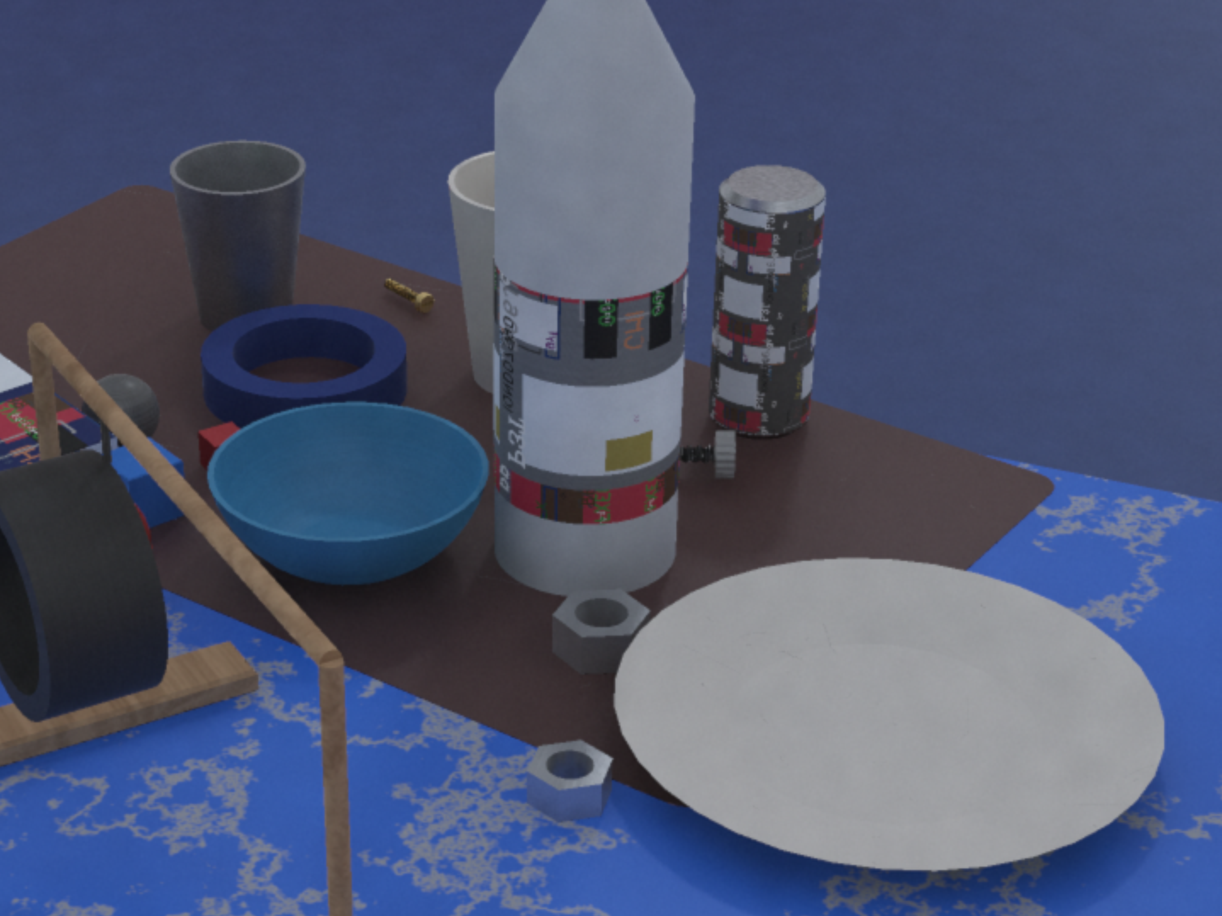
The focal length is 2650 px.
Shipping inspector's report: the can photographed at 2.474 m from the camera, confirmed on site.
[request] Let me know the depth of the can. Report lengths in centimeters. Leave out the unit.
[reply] 247.4
